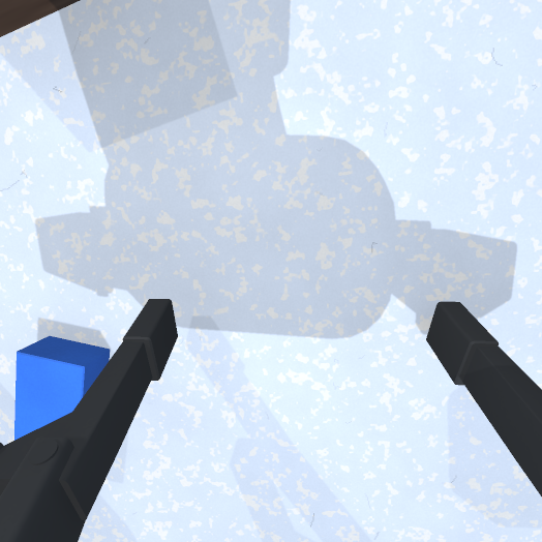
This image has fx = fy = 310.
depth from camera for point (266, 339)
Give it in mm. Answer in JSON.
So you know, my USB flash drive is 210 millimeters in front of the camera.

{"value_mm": 120}

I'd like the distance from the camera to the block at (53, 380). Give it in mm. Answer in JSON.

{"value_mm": 113}

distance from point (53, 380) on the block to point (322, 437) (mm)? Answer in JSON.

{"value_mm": 106}

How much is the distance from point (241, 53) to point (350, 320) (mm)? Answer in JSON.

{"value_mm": 101}

